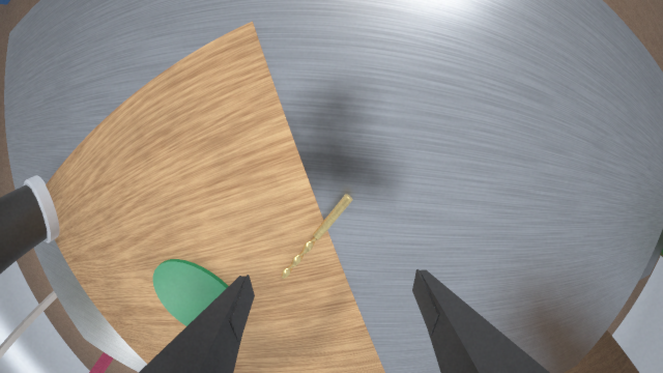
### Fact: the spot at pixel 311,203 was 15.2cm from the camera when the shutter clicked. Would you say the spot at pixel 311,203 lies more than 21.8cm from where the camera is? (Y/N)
N

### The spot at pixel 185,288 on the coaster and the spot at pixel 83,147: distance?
16.2cm

